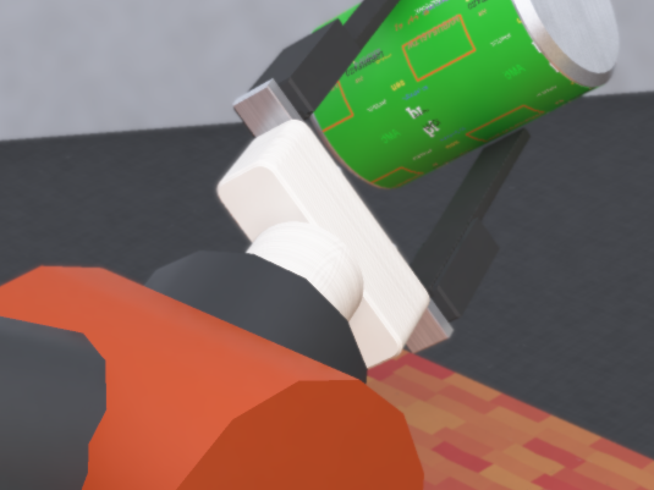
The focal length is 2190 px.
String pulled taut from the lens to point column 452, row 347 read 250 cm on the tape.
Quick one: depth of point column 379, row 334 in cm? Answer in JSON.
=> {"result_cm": 74.1}
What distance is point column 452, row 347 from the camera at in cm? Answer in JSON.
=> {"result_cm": 250}
